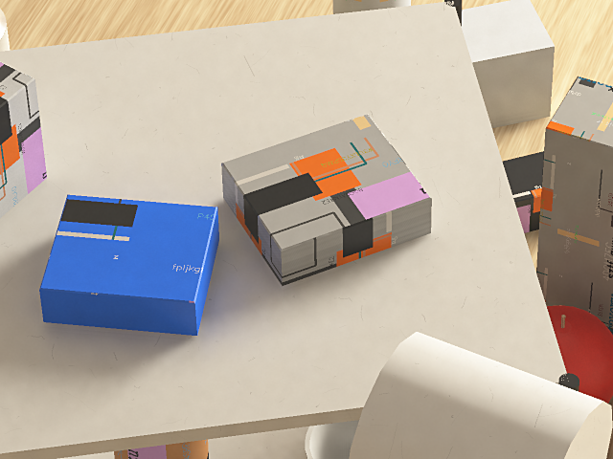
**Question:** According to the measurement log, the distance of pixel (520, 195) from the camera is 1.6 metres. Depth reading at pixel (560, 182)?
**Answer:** That's 1.47 metres.

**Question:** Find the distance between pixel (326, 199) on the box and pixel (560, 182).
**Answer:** I get 0.29 metres.

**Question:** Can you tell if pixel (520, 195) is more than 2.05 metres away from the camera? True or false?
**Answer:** False

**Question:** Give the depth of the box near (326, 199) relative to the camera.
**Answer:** 1.21 metres from the camera.

